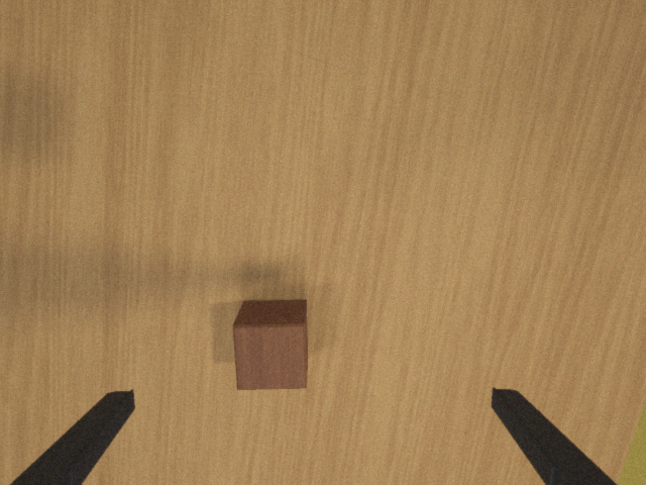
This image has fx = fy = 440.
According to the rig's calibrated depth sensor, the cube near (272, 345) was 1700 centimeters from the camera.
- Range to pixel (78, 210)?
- Close to 23.2 centimeters.
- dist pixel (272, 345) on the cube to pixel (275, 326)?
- 0.9 centimeters
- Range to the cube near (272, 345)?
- Roughly 21.3 centimeters. The 1700 centimeters figure must have the wrong number or unit.
